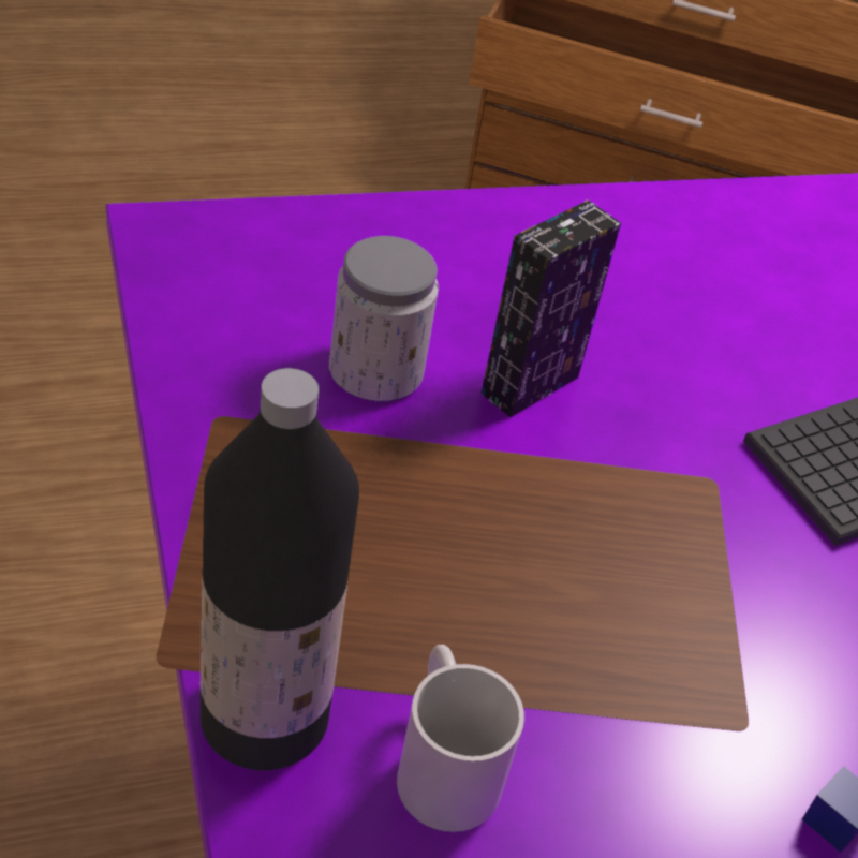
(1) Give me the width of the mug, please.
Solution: roughly 2.7 in
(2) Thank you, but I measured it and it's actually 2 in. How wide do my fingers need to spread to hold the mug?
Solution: 2 in
